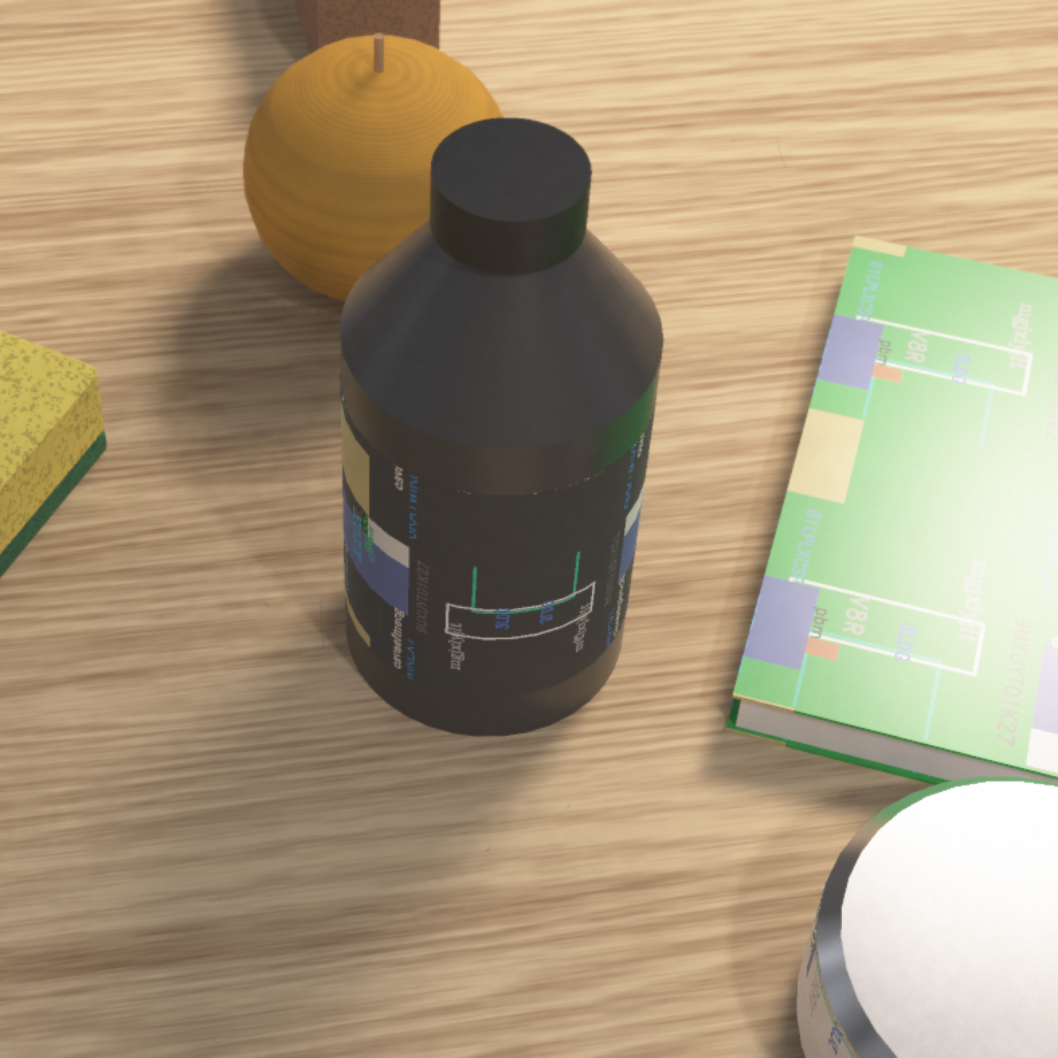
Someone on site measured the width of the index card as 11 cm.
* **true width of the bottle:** 6.2 cm
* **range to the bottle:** 40.6 cm
